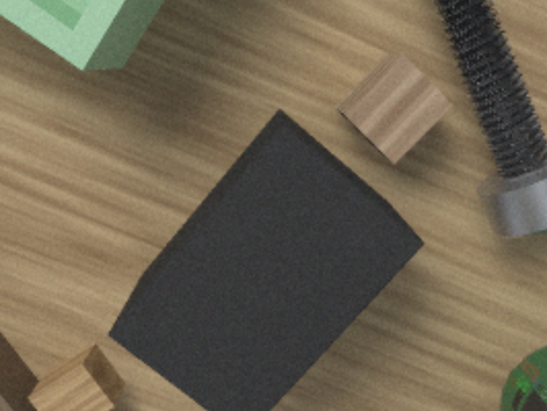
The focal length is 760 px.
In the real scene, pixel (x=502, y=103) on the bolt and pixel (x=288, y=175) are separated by 8.8 centimeters, point to point.
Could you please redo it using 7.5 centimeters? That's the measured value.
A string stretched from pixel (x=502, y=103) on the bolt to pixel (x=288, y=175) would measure 7.5 centimeters.
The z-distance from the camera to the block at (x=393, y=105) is 21.8 centimeters.
